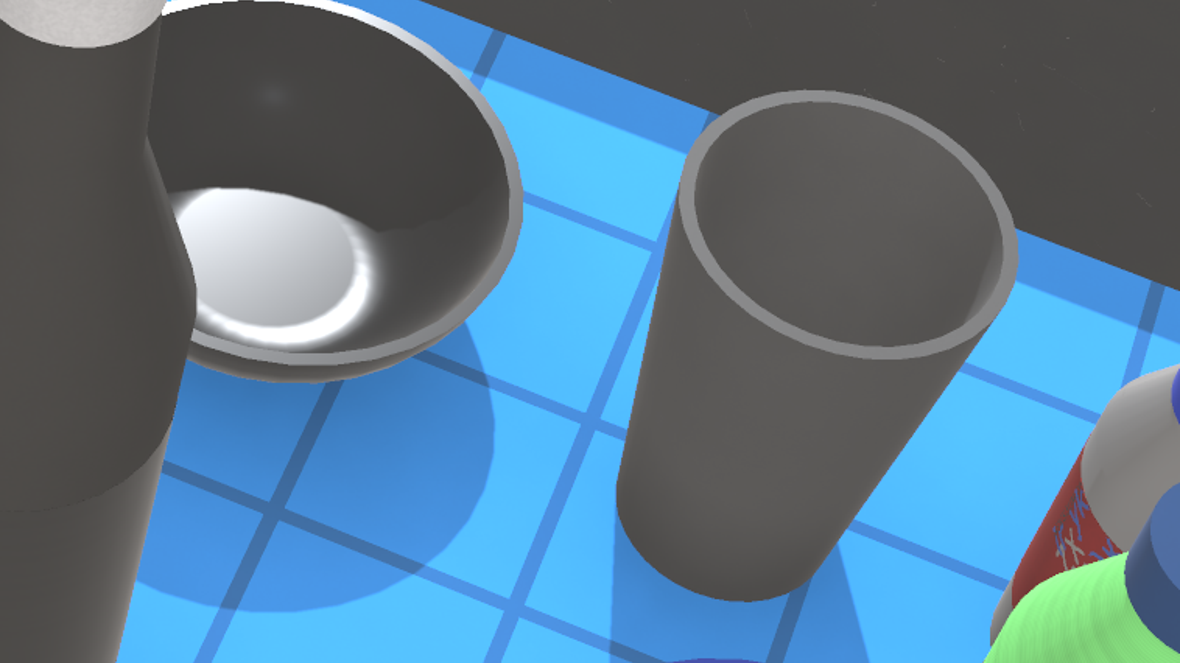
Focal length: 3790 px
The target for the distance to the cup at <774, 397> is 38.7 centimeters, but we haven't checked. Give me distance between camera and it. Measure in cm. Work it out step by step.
Real size: about 6.0 cm
Opposite edges: (664, 255), (914, 432)
Apparent size = sqrt((914 - 664)^2 + (432 - 255)^2) = 306 px
Distance from the camera = focal length * real size / apparent size = 3790 * 6.0 / 306 = 74.3 cm
